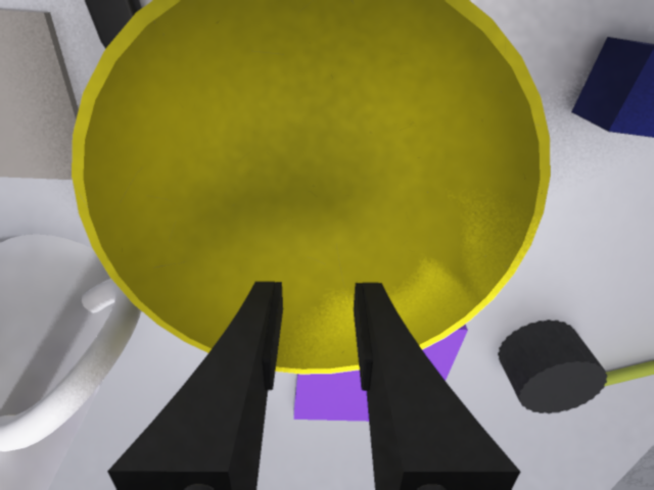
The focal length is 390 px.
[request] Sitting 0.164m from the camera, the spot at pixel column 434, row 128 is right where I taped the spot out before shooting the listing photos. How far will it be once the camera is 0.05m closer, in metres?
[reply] That comes to 0.114m.
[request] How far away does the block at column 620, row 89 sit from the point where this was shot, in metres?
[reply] It's 0.152m away.
